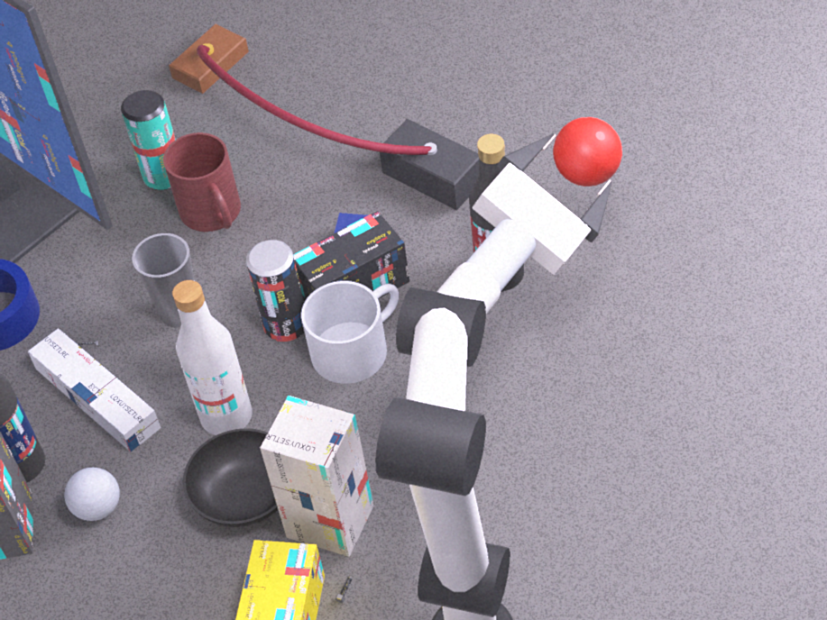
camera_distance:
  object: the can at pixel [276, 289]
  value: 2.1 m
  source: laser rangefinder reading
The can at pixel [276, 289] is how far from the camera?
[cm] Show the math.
Depth = 210.0 cm (as stated)
No estimate is needed, so the answer is 210.0 cm.
